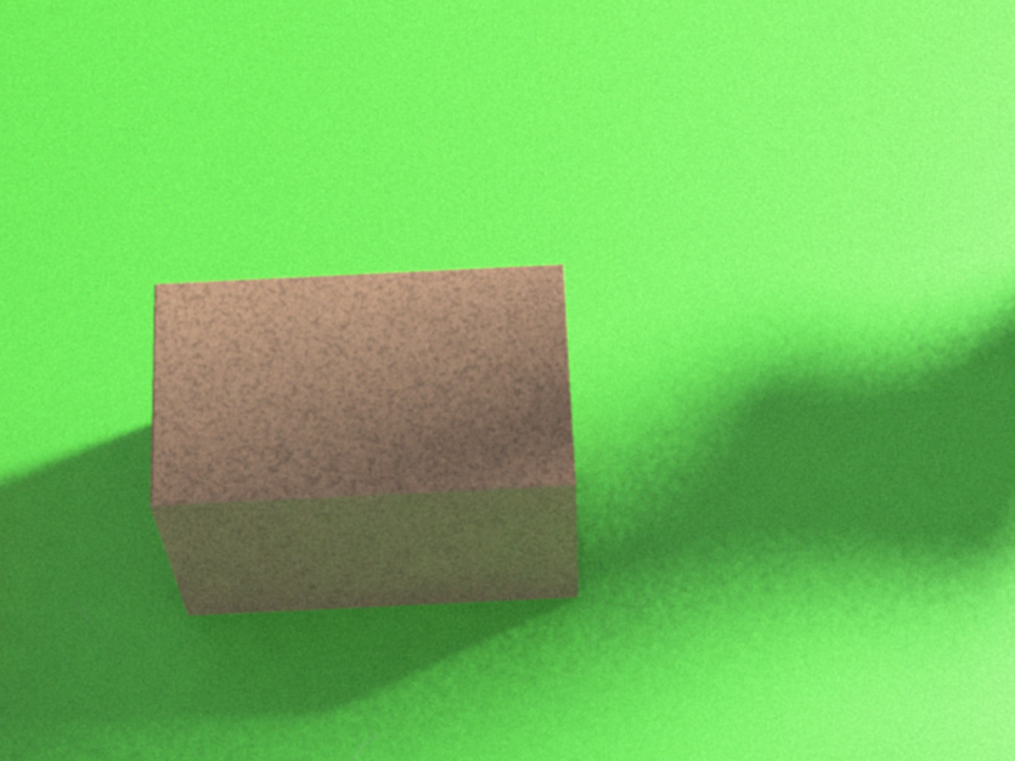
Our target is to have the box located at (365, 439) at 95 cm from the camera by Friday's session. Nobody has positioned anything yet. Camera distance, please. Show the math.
Actual size: about 11.8 cm
Edges: (150, 450), (573, 430)
Size in the image = sqrt((573 - 150)^2 + (450 - 430)^2) = 423 px
Focal length: about 2920 px
Distance = focal length * actual size / size in the image = 2920 * 11.8 / 423 = 81.5 cm
